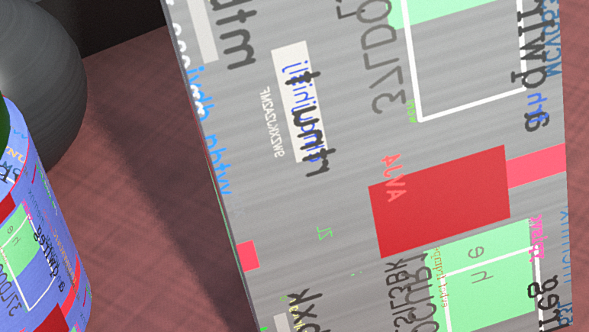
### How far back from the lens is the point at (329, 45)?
34.2 cm

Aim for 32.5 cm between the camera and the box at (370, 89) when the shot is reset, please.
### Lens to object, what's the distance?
35.5 cm

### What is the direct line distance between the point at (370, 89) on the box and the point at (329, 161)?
2.4 cm

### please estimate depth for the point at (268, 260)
38.6 cm

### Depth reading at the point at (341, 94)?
35.4 cm

